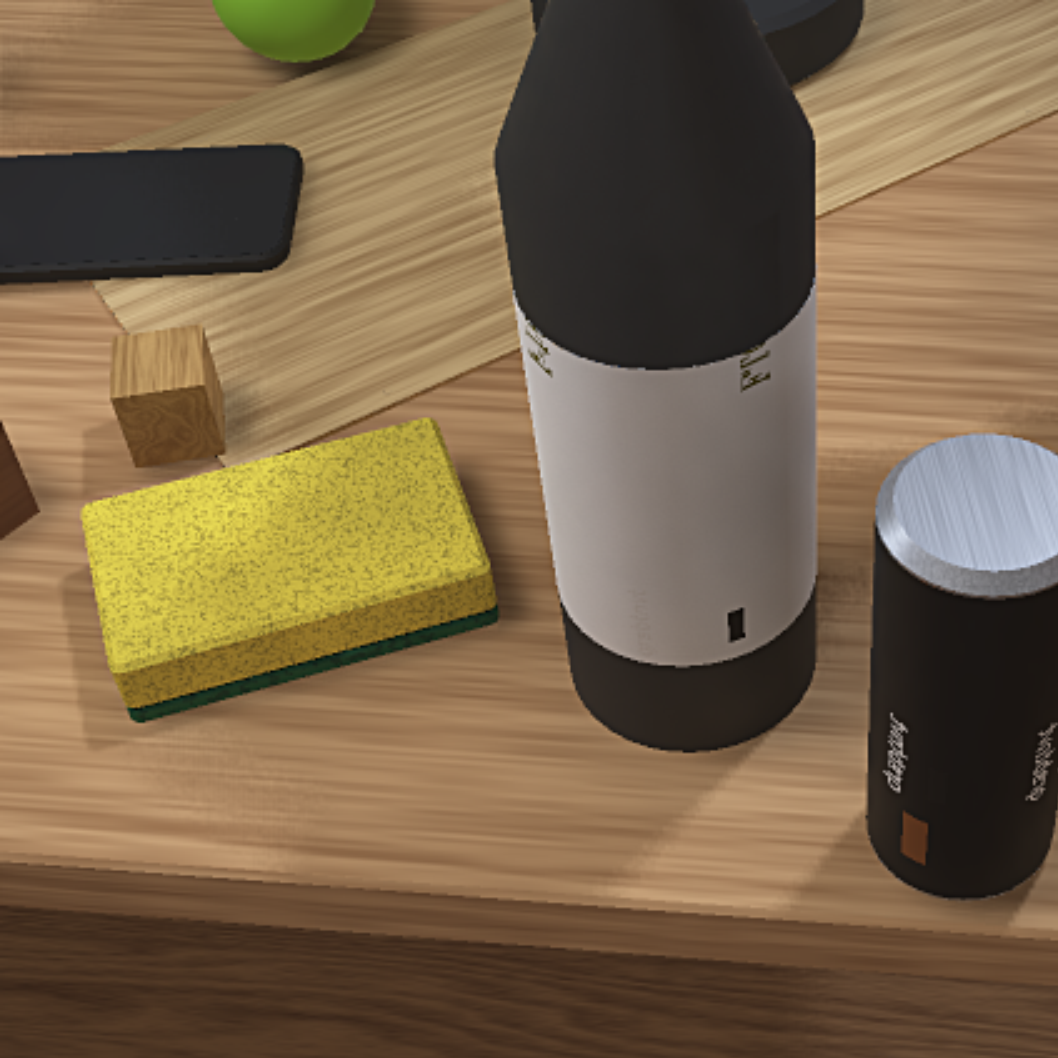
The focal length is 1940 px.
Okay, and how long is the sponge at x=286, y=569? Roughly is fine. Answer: 11 centimetres
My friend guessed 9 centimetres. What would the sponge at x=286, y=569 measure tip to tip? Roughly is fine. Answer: 11 centimetres
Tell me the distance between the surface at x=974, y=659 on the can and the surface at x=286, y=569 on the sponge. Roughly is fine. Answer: 24 centimetres
